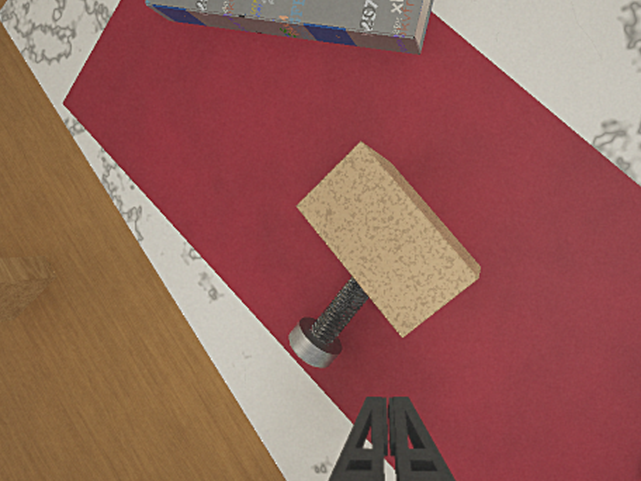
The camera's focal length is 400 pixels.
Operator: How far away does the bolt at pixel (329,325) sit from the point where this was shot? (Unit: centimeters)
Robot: 28.1
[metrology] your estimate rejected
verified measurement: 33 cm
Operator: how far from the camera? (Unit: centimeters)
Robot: 33
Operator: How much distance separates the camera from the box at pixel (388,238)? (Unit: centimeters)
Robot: 25.5
